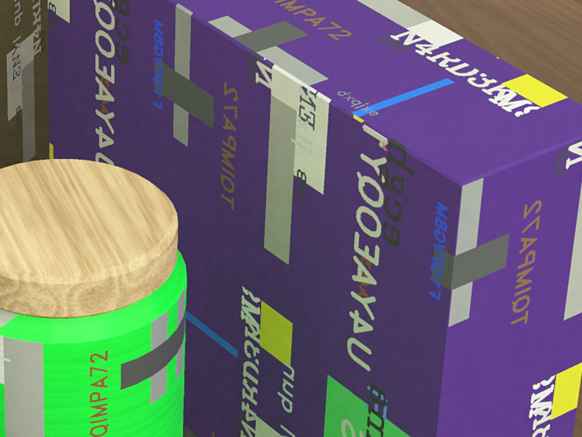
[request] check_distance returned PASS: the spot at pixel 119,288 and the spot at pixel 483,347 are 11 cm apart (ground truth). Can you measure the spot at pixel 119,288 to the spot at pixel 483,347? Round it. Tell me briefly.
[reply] Using the given value, 11 cm.
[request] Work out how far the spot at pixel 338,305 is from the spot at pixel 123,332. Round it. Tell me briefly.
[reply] I get 8 cm.
